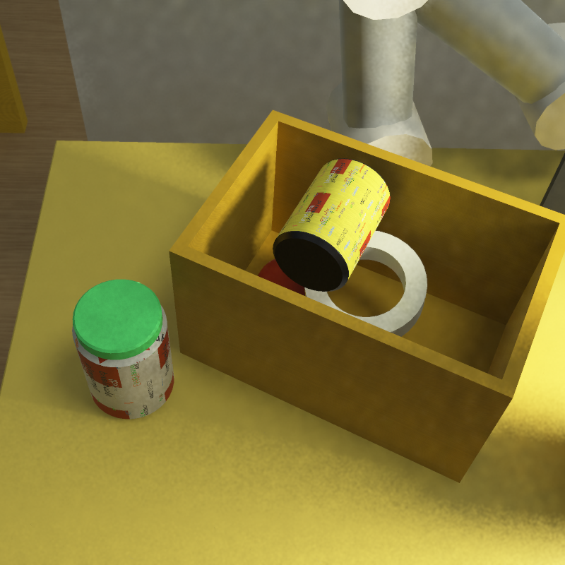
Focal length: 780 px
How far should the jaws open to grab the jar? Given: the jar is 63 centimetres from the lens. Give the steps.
Distance = 63.0 cm (given)
Edges: (79, 356), (168, 341)
Span in pixels = √((168 - 79)² + (356 - 341)²) = 90 px
Actual span = distance × span in pixels / focal length = 63.0 × 90 / 780 = 7.3 cm
